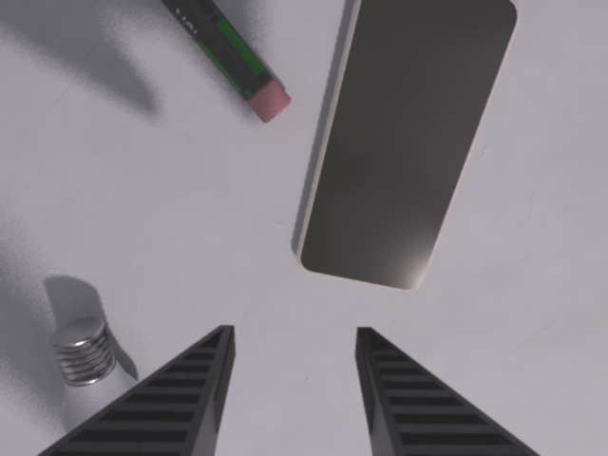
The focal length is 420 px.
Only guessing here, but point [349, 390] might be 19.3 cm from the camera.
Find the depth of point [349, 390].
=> 25.8 cm
